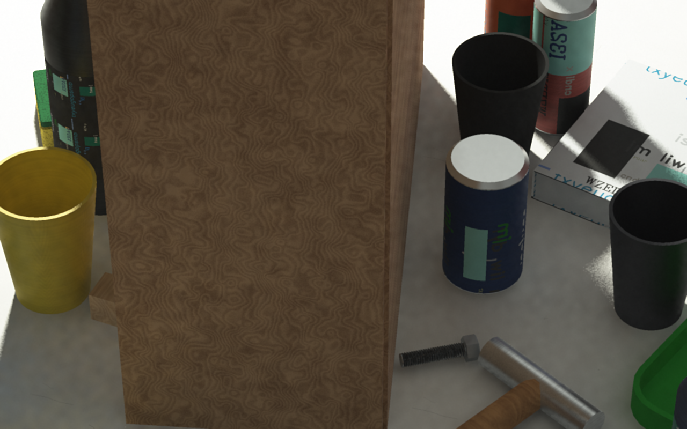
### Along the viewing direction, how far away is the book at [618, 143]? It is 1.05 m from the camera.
1.05 m.

